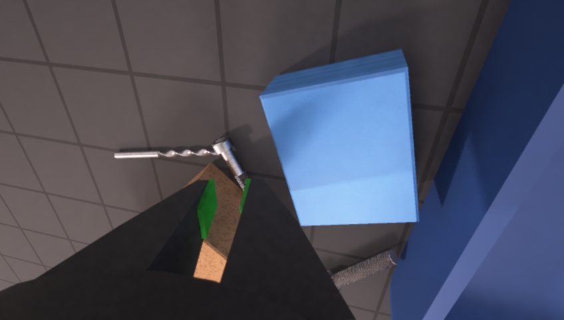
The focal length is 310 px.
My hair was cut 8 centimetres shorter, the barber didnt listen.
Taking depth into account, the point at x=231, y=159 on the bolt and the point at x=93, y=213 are 12 centimetres apart.
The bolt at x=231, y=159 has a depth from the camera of 14 centimetres.
